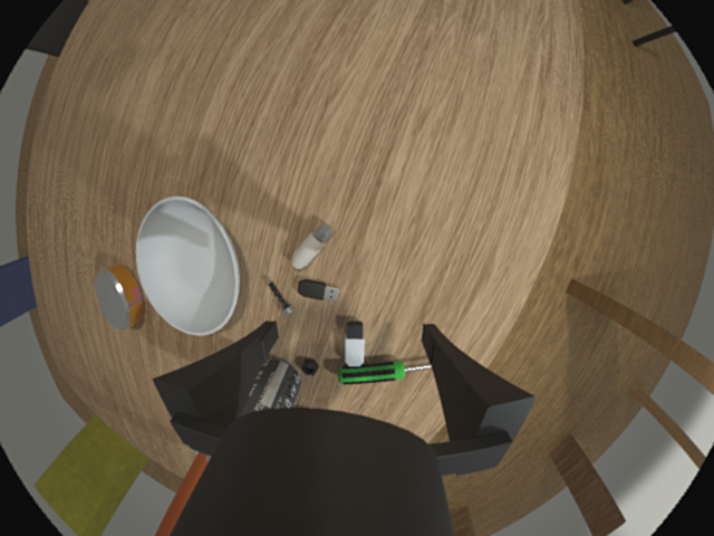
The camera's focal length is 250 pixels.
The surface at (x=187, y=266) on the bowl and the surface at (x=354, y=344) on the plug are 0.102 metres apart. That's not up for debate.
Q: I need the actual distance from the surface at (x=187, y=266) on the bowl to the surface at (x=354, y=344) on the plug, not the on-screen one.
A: 0.102 metres
